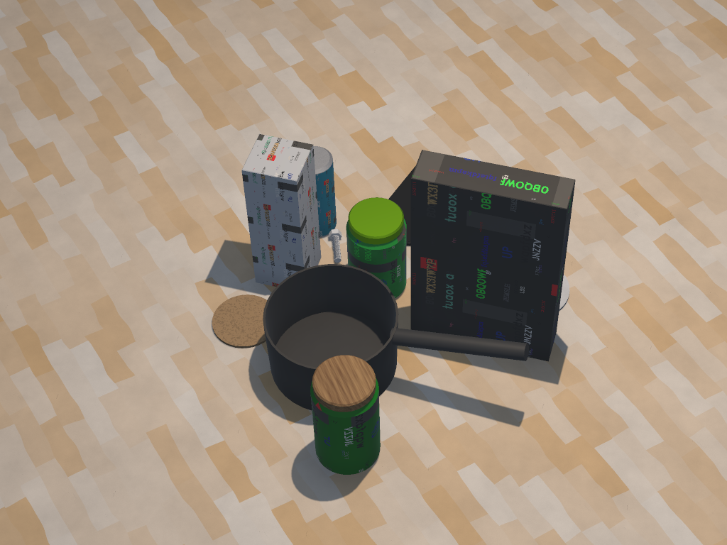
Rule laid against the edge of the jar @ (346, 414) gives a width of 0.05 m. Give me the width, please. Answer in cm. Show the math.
Actual size: about 5.0 cm (given)
No estimate is needed, so the answer is 5.0 cm.
